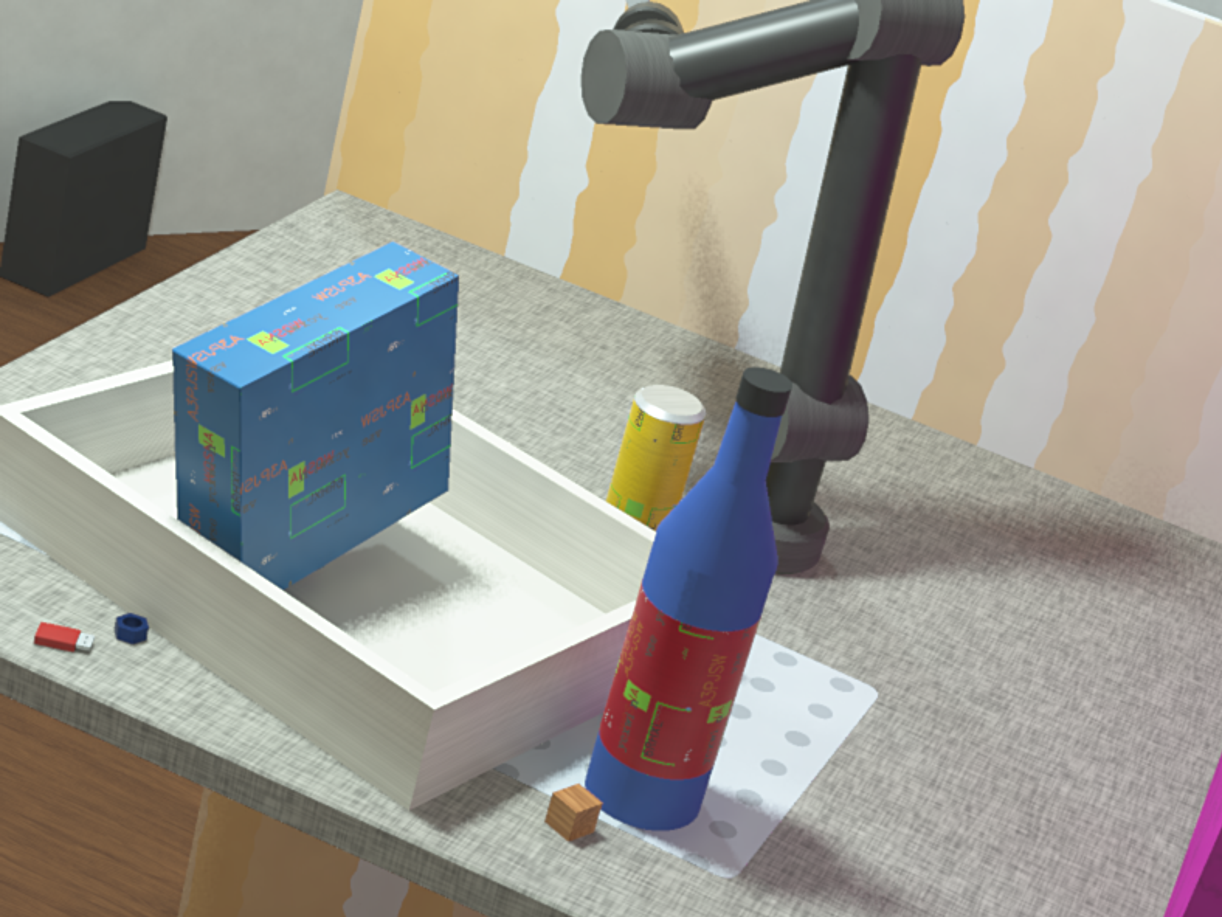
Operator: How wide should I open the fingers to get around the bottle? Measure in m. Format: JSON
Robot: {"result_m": 0.07}
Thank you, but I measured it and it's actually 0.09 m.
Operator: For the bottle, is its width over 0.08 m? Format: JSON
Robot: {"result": true}
